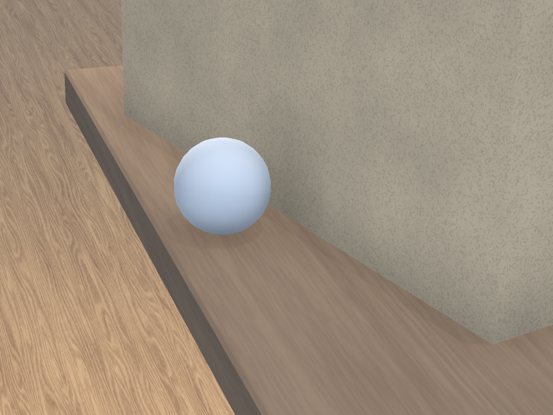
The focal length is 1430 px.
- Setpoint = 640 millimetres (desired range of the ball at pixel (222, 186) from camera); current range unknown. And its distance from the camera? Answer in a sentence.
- The depth at the ball at pixel (222, 186) is 805 millimetres.
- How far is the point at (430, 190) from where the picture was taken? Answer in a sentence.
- The point at (430, 190) sits 739 millimetres from the camera.
